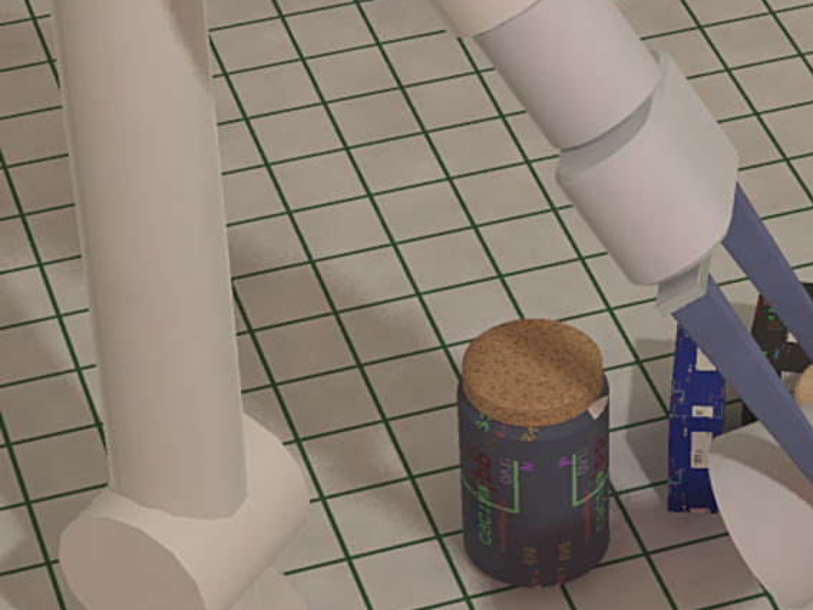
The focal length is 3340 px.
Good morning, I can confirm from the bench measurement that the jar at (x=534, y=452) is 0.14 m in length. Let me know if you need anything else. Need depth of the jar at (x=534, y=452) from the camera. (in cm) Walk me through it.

Real size ≈ 14.0 cm (as stated)
Opposite edges: (533, 319), (533, 587)
Apparent size = 587 - 319 = 268 px
Distance from the camera = focal length * real size / apparent size = 3340 * 14.0 / 268 = 174.5 cm
